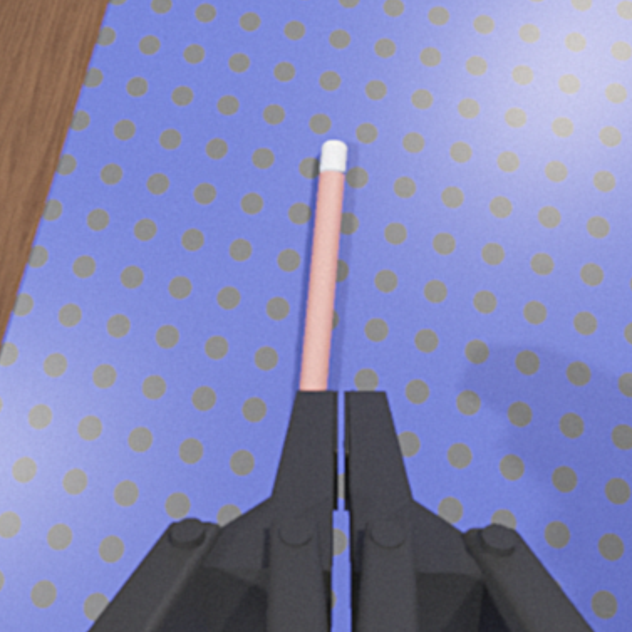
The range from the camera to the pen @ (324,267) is 17.8 cm.
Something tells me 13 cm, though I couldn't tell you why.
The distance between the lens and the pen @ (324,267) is 17.8 cm.
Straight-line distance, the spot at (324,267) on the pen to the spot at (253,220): 3 cm.
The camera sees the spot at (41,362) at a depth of 18.4 cm.
